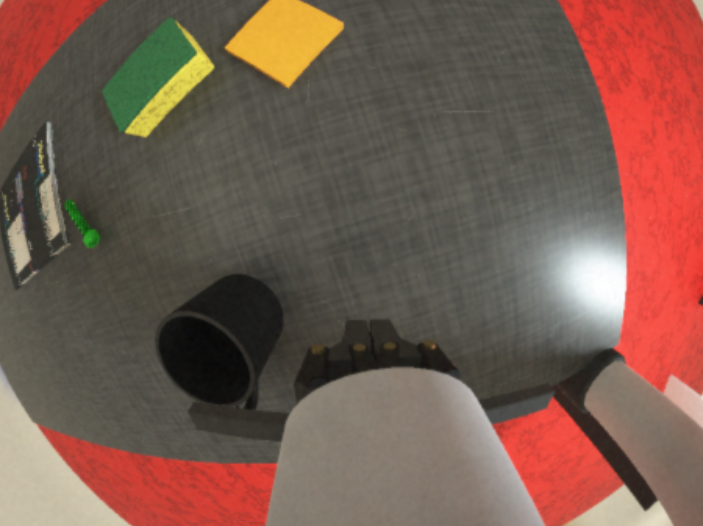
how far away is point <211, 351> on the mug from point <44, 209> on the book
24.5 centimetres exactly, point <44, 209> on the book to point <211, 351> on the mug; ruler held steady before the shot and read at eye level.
It comes to 24.5 centimetres.
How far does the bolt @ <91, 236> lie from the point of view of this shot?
16.1 centimetres.
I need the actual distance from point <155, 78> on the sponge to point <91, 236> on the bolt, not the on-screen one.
It comes to 13.8 centimetres.
